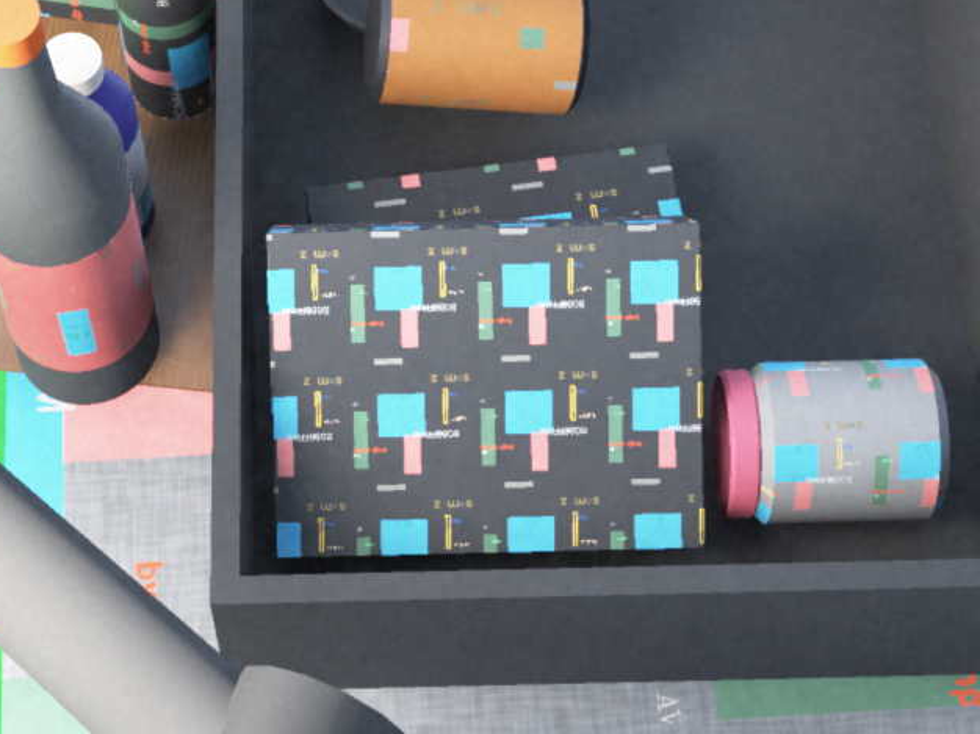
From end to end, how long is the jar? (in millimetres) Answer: ~115 mm
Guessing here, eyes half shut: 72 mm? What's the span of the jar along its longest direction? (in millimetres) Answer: ~115 mm
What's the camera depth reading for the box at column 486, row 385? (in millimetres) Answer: ~1152 mm
